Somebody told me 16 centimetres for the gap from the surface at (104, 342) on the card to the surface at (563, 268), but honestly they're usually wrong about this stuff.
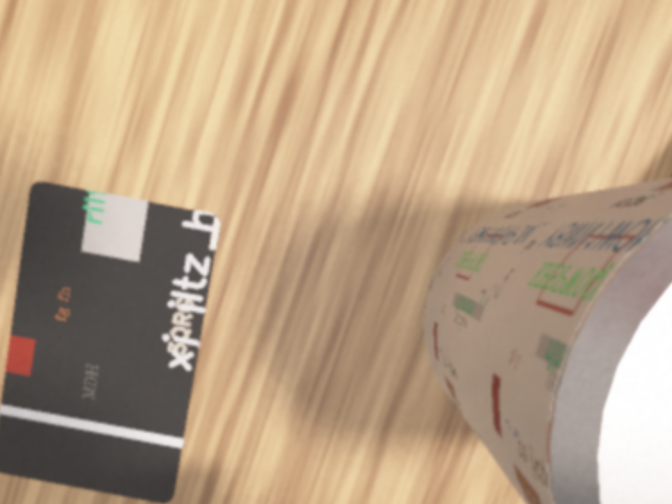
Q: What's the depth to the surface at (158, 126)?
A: 19.5 centimetres, roughly.
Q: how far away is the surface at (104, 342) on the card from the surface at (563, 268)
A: approx 14.2 centimetres
